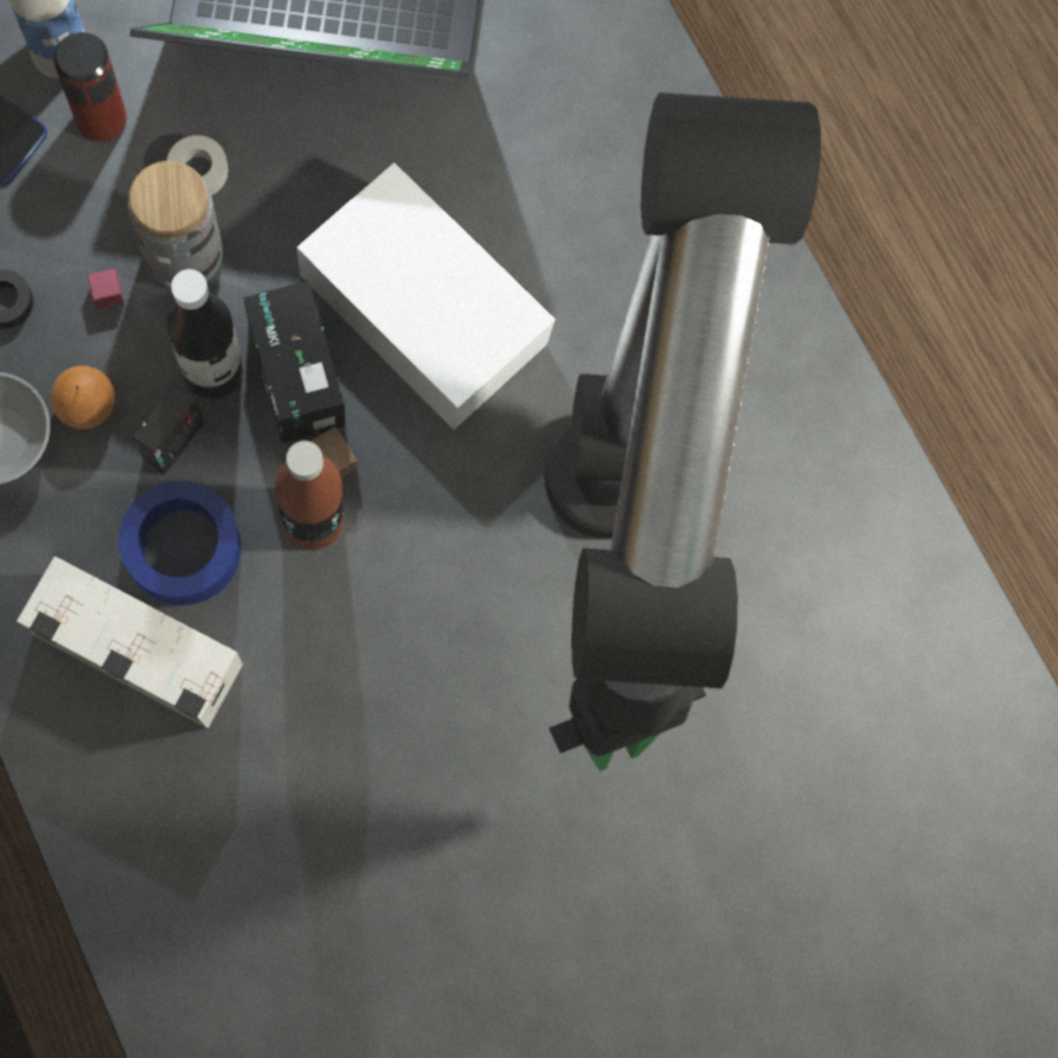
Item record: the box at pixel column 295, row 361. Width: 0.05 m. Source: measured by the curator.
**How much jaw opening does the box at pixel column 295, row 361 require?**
0.05 m.

